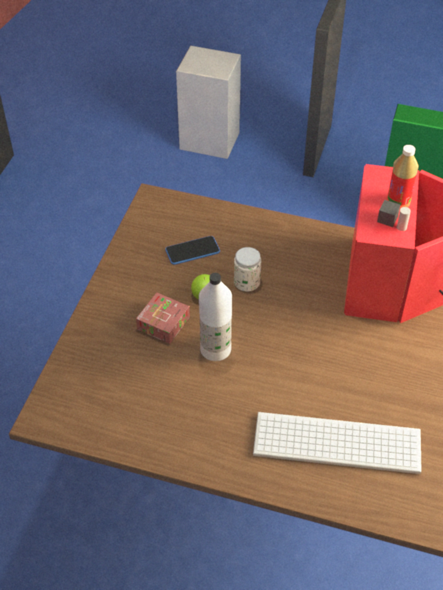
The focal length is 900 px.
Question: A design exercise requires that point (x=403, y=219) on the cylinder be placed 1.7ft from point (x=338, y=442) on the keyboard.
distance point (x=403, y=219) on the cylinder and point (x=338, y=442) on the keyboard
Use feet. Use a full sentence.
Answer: The direct distance between point (x=403, y=219) on the cylinder and point (x=338, y=442) on the keyboard works out to 2ft.

